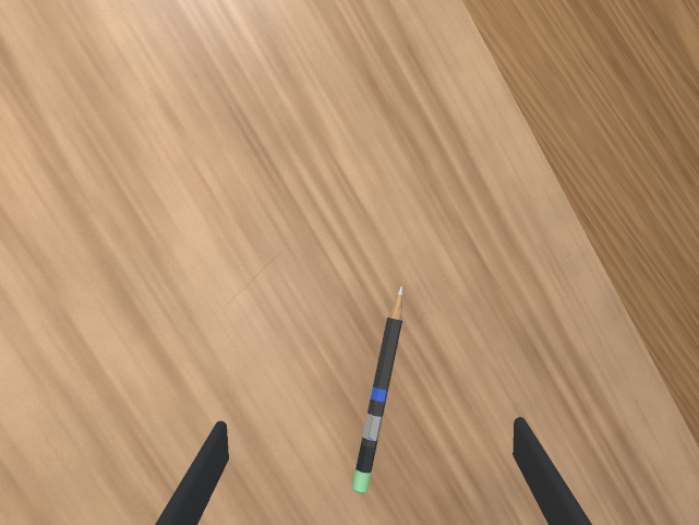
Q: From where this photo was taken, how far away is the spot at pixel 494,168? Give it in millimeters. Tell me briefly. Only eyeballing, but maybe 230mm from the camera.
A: Looks like 255 mm.
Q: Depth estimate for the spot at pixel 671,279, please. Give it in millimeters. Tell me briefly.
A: Roughly 274 mm from the viewpoint.
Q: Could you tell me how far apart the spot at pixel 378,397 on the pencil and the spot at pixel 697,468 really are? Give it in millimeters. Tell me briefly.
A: About 180 mm.
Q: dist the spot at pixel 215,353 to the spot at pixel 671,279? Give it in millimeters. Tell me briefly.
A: Looks like 229 mm.
